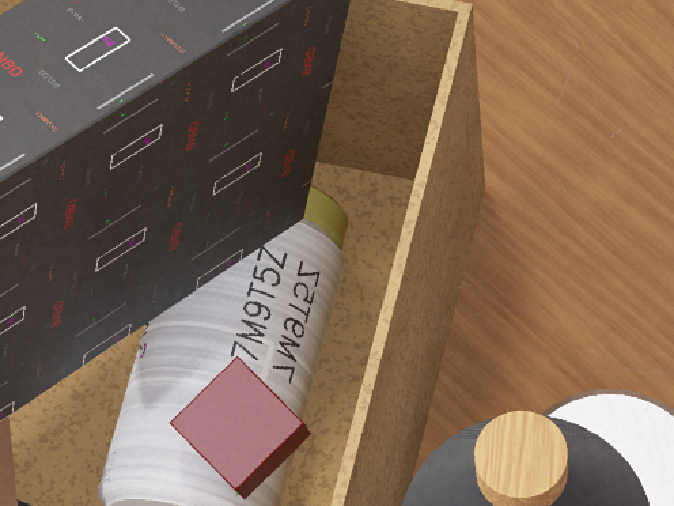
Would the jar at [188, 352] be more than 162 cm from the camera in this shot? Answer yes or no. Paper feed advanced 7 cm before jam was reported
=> No.
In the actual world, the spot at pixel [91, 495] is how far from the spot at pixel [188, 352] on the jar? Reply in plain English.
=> Straight-line distance, the spot at pixel [188, 352] on the jar to the spot at pixel [91, 495]: 9 cm.
